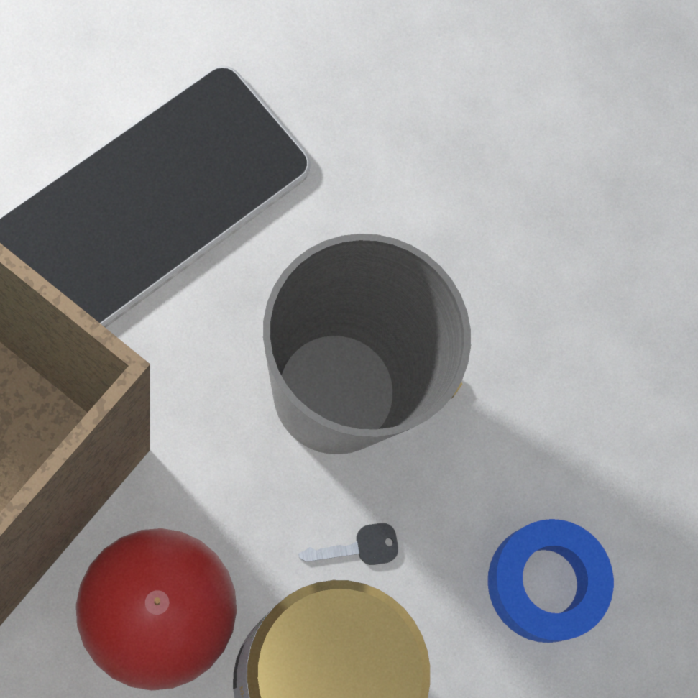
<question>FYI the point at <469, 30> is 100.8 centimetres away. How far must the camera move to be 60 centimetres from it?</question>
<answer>That comes to 40.8 centimetres.</answer>
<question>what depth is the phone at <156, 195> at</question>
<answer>The range from the camera to the phone at <156, 195> is 93.6 centimetres.</answer>
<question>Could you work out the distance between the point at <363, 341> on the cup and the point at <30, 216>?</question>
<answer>From the point at <363, 341> on the cup to the point at <30, 216> it is 22.7 centimetres.</answer>
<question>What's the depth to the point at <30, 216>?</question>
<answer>The point at <30, 216> is at a depth of 92.1 centimetres.</answer>
